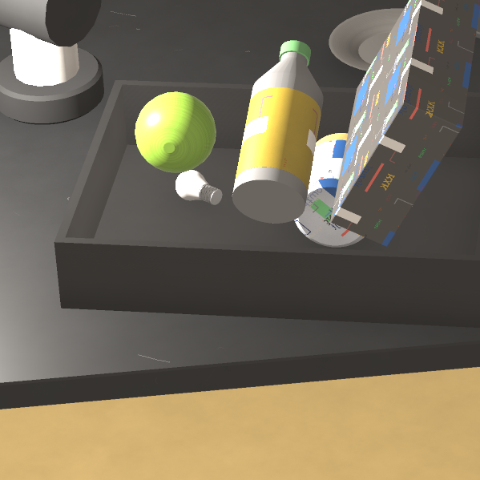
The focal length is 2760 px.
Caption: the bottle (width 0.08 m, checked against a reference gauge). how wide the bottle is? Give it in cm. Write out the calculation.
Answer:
True size = 8.0 cm, as given
There's nothing to calculate: the width is 8.0 cm.
